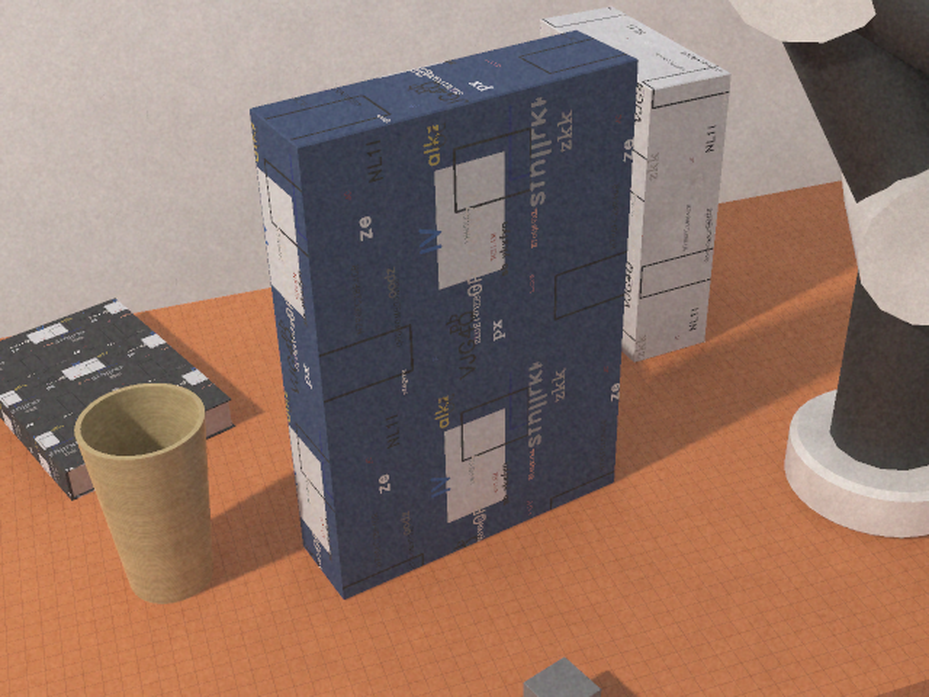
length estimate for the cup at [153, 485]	0.124m.
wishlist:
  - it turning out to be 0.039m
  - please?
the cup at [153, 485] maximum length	0.124m.
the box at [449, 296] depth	0.646m.
